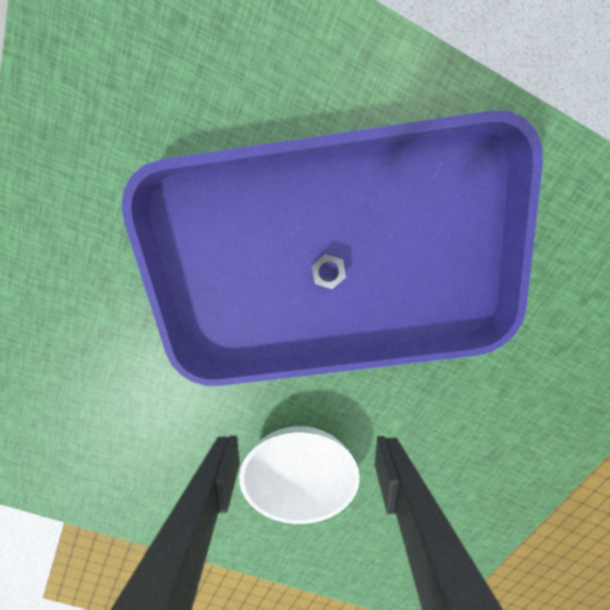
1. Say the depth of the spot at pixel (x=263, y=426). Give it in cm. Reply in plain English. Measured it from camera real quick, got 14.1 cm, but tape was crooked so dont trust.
Seen from the camera, the spot at pixel (x=263, y=426) lies at a depth of 23.9 cm.
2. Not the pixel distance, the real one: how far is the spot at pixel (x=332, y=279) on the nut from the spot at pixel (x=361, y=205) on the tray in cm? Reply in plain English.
The straight-line distance between the spot at pixel (x=332, y=279) on the nut and the spot at pixel (x=361, y=205) on the tray is 4.7 cm.
